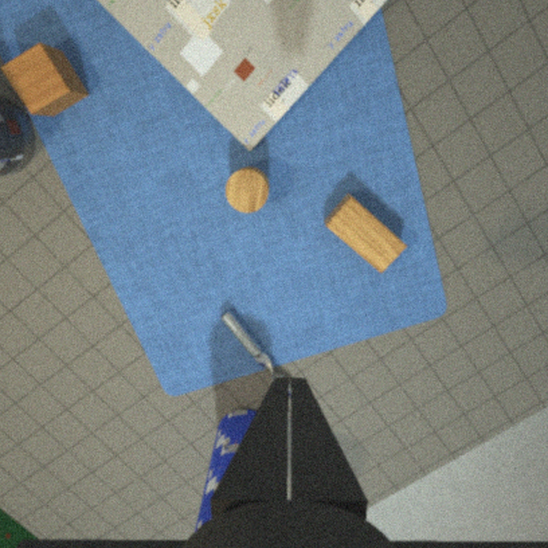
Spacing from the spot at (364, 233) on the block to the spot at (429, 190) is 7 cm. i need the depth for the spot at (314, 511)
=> 9.5 cm.
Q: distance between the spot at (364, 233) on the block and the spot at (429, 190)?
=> 7 cm.
